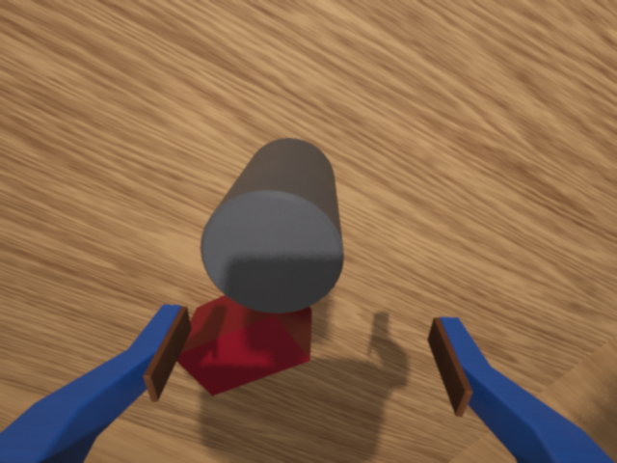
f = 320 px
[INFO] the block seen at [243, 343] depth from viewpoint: 161 millimetres
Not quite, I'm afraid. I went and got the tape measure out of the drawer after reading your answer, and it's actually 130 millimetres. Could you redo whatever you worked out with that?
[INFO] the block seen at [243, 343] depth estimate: 130 millimetres
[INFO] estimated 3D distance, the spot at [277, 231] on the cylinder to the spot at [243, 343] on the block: 73 millimetres
